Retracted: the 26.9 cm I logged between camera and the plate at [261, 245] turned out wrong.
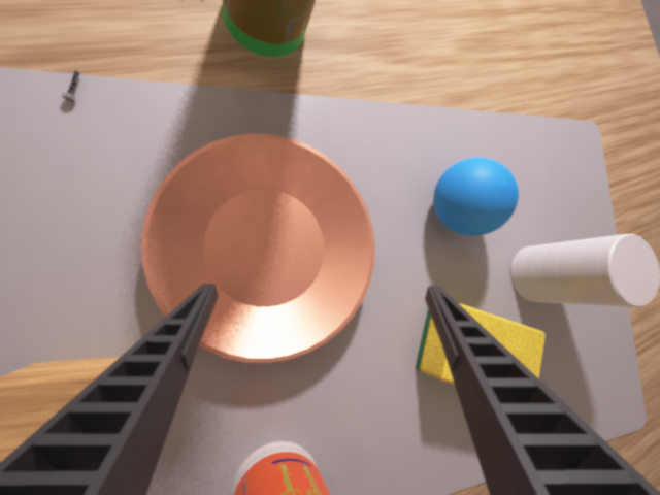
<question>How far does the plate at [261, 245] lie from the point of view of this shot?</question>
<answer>23.8 cm</answer>
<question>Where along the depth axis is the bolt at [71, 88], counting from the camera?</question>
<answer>21.2 cm</answer>
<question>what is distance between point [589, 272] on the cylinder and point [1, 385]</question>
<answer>35.6 cm</answer>
